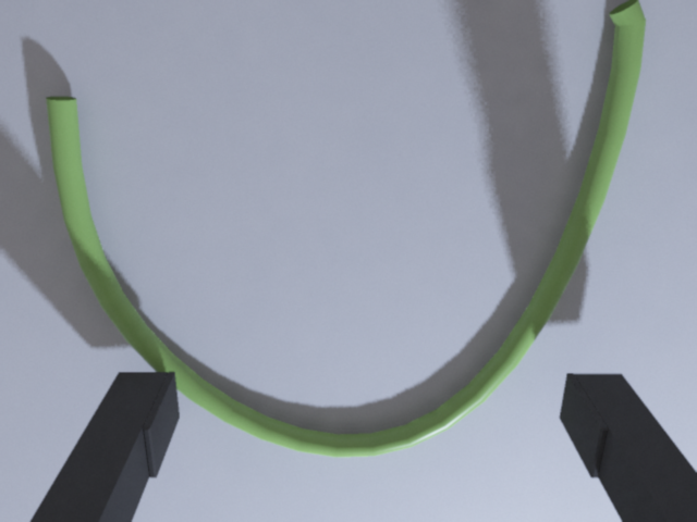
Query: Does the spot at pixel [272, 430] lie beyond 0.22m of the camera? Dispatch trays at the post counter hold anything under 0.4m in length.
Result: no
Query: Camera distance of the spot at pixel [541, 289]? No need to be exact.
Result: Approximately 0.17m.
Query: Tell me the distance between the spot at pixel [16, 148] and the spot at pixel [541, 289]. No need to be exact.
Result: approx 0.14m
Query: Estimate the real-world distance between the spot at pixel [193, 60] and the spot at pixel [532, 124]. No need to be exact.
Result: 0.09m or so.
